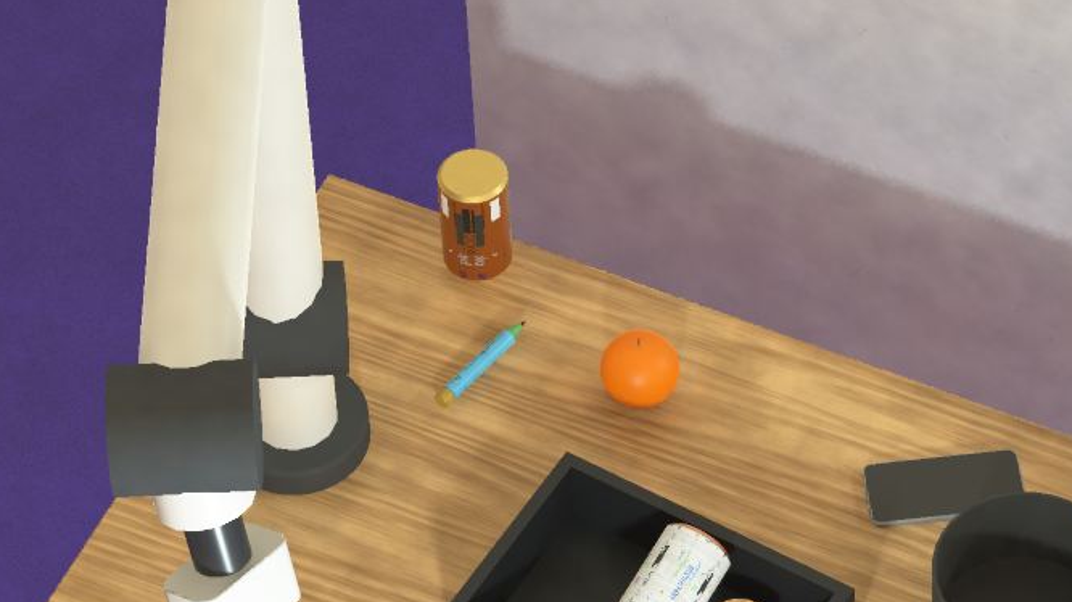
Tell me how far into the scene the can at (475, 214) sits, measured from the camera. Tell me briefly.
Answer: Roughly 457 cm from the viewpoint.
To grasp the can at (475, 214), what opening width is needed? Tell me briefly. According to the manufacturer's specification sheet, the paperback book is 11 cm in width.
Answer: Close to 6 cm.
